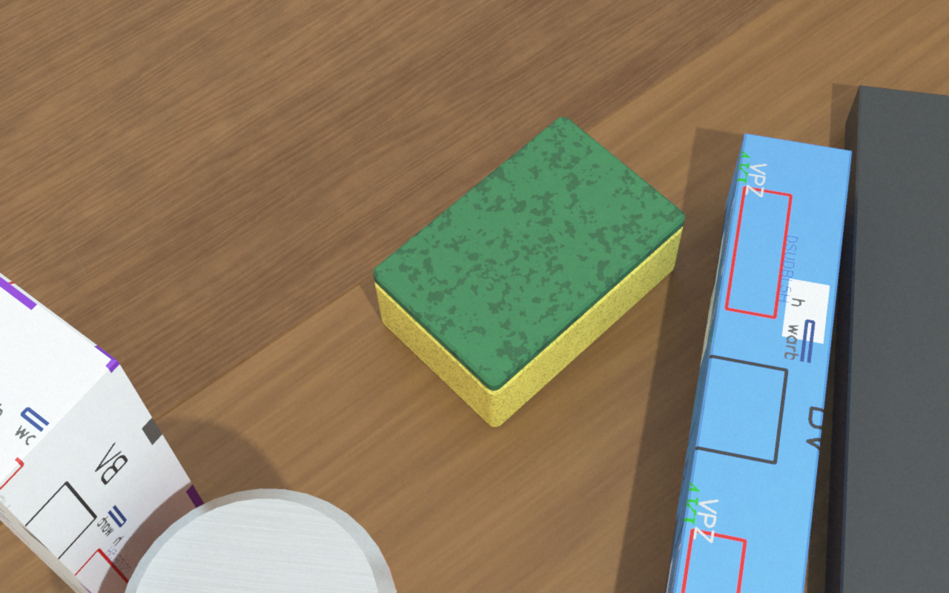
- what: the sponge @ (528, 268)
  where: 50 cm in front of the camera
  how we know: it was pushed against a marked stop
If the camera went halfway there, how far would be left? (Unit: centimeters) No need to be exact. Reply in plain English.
That comes to 25 cm.
